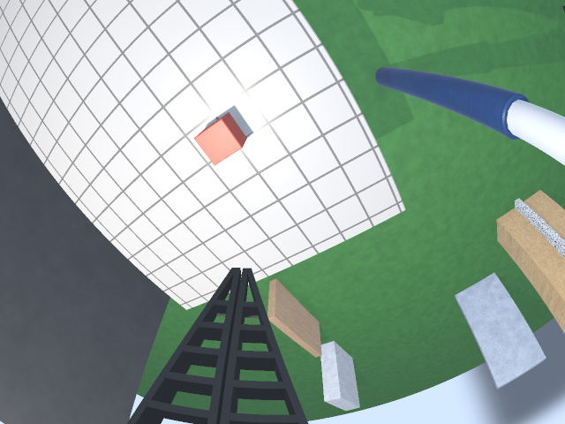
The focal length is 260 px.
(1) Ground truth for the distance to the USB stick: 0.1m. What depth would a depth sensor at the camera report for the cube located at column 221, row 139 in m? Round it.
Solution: Approx. 0.34m.
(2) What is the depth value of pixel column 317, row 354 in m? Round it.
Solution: Approx. 1.6m.
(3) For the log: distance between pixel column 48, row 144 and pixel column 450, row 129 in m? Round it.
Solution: Approx. 1.51m.
